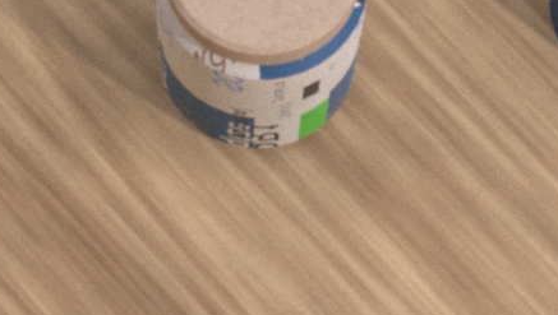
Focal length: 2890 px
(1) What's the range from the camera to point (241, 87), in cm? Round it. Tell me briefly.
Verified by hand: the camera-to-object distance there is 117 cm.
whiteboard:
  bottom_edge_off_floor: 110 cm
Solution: From what you told me, 117 cm.
